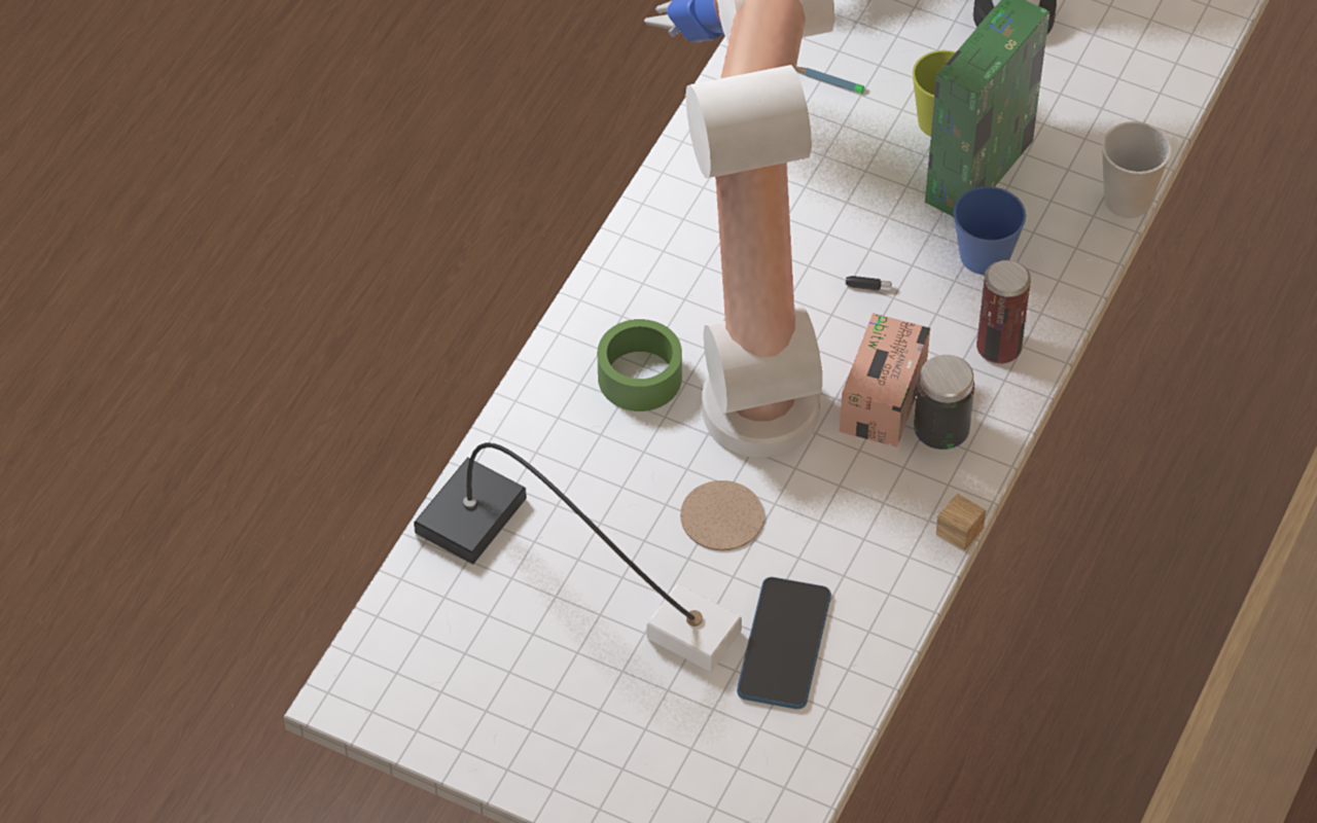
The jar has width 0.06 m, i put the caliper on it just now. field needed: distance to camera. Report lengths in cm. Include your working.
True span = 6.0 cm (given)
Endpoints: (915, 398), (973, 405)
Apparent span = √((973 − 915)² + (405 − 398)²) = 58 px
Focal length ≈ 3460 px
Distance from the camera = focal length × true span ÷ apparent span = 3460 × 6.0 ÷ 58 = 357.9 cm
